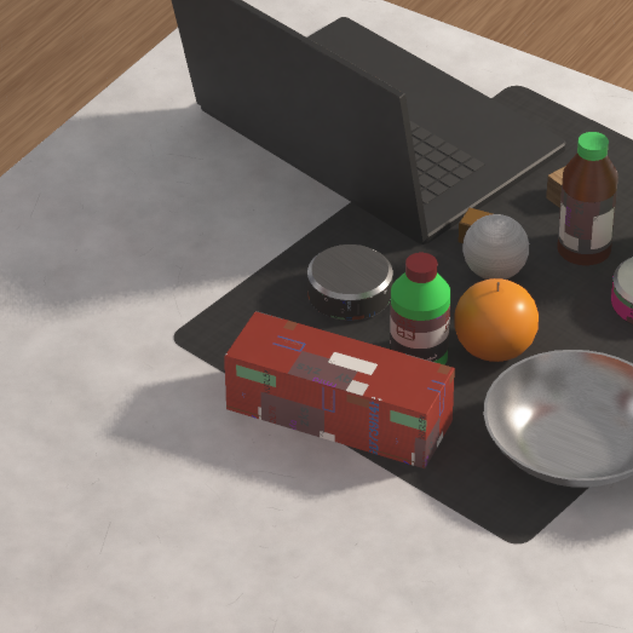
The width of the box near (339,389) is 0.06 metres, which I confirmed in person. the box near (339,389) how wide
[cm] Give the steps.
Actual span ~ 6.0 cm, as given
There's nothing to calculate: the width is 6.0 cm.
